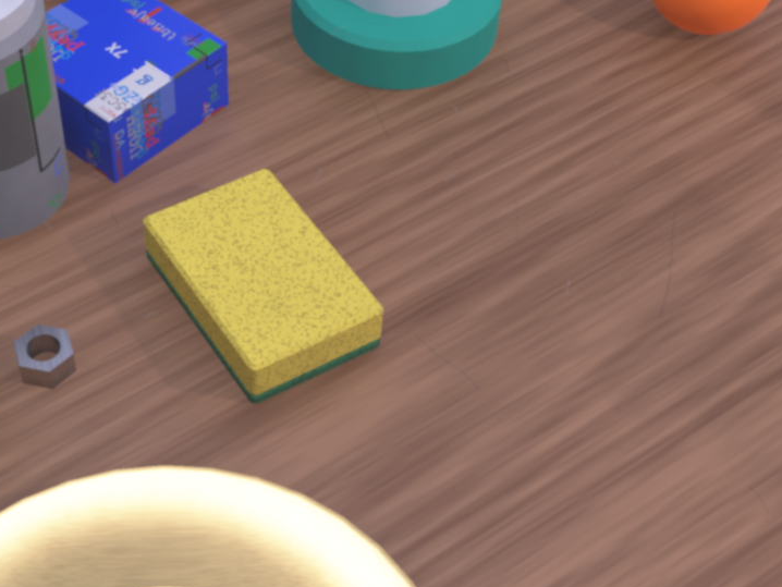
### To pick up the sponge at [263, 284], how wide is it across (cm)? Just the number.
7.6

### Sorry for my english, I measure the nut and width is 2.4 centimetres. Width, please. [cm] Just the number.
2.4

